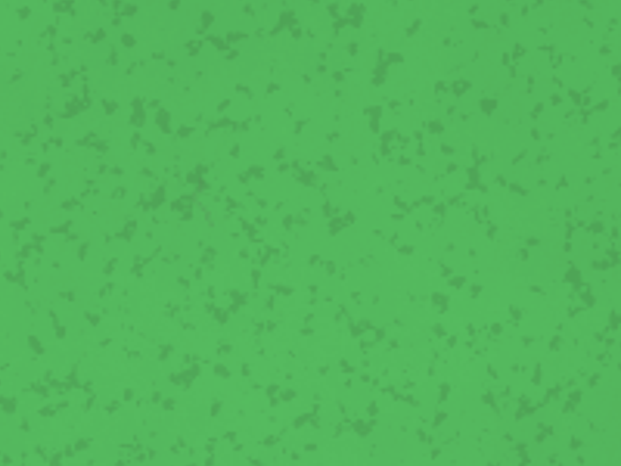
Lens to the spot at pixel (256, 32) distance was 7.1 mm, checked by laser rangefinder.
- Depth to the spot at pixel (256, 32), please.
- 7.1 mm can't be right. It looks like about 241 mm.
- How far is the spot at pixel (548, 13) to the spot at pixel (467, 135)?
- around 20 mm
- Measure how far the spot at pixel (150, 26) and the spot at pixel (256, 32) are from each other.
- around 15 mm
